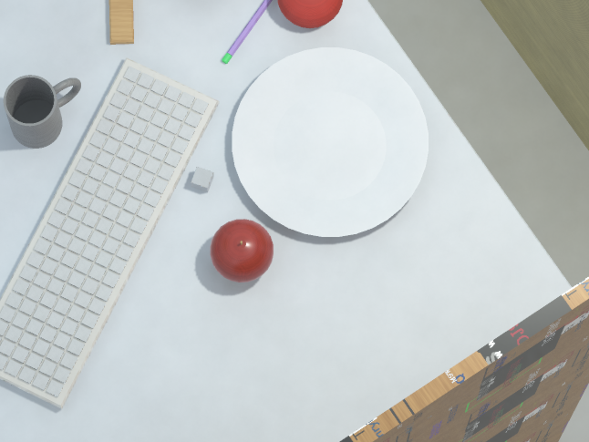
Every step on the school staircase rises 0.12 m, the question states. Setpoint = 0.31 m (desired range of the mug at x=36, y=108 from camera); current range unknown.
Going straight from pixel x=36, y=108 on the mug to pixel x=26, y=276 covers 0.22 m.
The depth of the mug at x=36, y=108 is 3.79 m.
